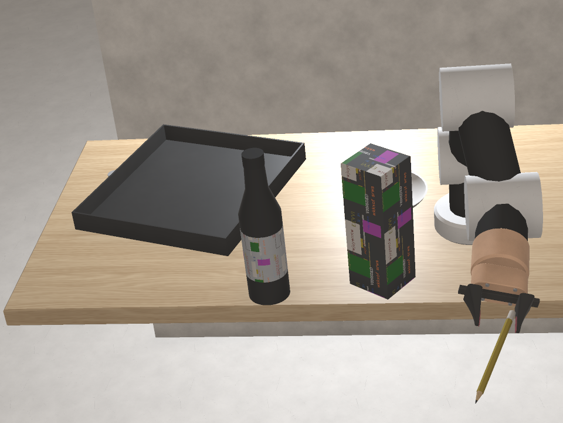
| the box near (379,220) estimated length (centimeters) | 22 |
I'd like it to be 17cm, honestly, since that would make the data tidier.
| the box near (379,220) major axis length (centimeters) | 22 |
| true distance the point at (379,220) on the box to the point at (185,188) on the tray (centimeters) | 48 |
